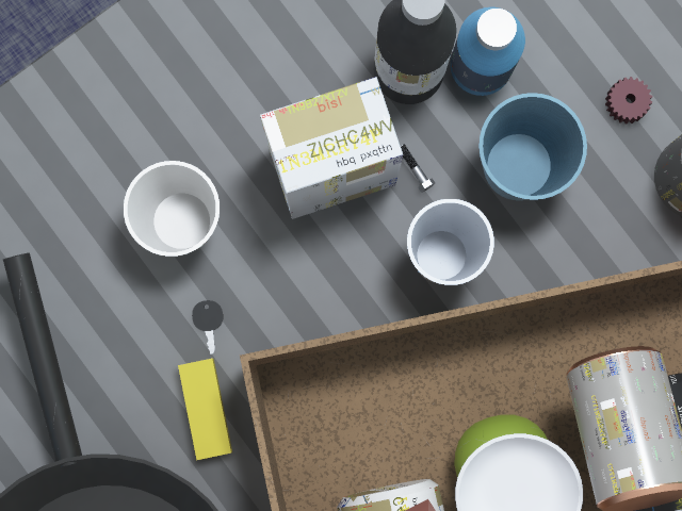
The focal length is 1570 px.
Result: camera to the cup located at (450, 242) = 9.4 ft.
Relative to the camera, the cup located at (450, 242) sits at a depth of 9.4 ft.
